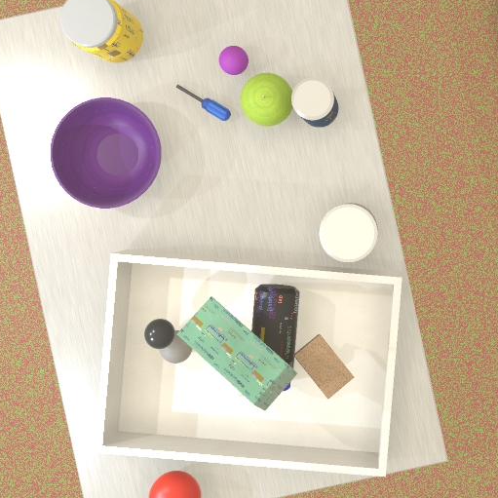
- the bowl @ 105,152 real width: 14.4cm
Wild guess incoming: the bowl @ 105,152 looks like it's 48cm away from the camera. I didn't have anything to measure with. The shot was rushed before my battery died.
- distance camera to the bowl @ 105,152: 124.2cm
